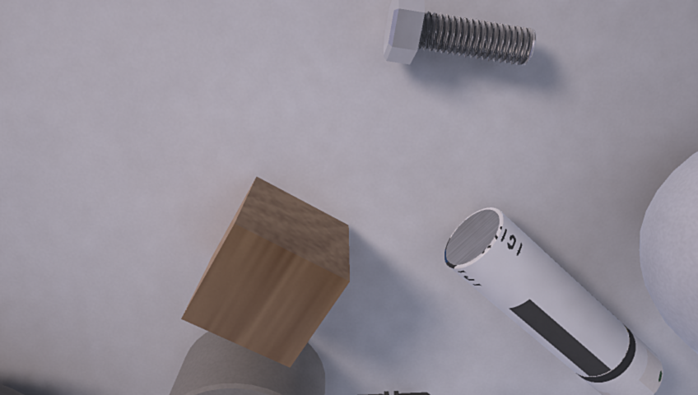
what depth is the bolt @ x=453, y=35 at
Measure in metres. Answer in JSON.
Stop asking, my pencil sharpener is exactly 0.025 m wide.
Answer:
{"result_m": 0.099}
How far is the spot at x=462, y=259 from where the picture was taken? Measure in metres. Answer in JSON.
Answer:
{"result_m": 0.114}
